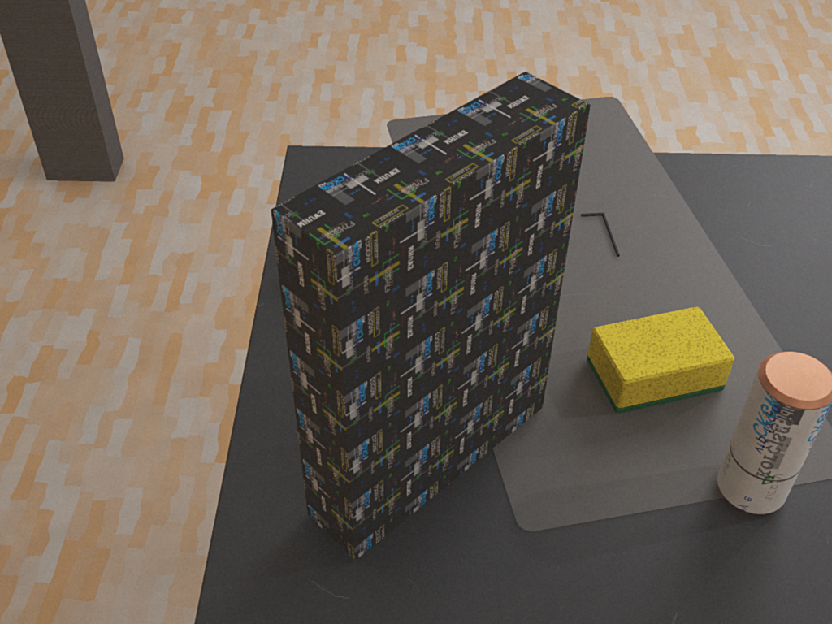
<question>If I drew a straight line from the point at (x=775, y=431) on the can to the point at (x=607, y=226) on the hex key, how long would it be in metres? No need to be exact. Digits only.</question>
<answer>0.36</answer>
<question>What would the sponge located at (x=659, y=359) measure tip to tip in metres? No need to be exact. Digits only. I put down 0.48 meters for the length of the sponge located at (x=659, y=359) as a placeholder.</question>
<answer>0.11</answer>
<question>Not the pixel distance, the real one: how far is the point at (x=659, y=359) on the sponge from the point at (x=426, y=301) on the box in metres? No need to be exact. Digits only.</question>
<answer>0.29</answer>
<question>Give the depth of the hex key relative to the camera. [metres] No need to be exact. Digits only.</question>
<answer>0.99</answer>
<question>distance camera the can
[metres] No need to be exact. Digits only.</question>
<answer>0.68</answer>
